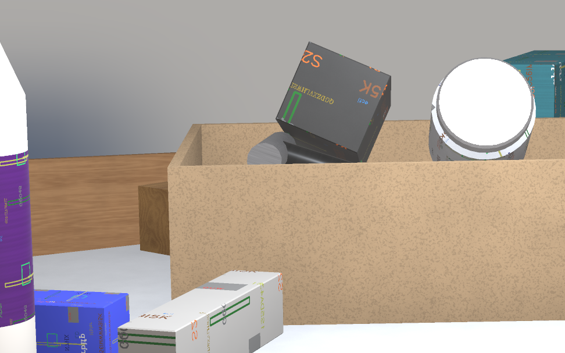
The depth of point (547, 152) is 147 cm.
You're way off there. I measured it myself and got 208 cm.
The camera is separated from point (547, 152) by 208 cm.
